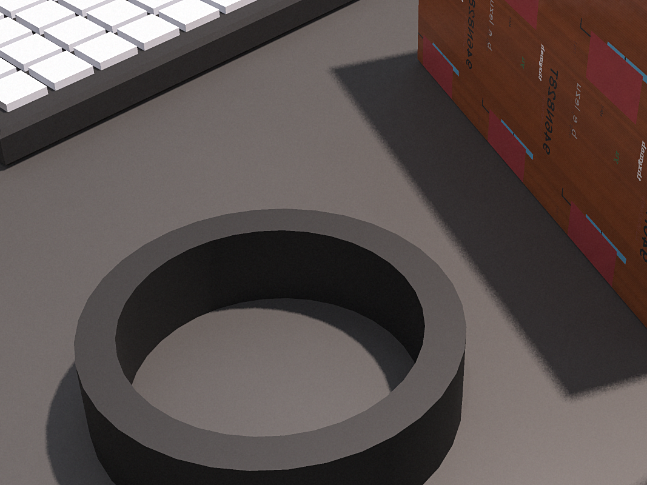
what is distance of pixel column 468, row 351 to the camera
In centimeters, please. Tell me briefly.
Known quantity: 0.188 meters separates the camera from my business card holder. The distance between the lens and pixel column 468, row 351 is 32.7 cm.
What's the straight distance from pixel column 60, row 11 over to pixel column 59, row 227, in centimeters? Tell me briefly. Measured in 3D, the distance from pixel column 60, row 11 to pixel column 59, row 227 is 11.4 cm.
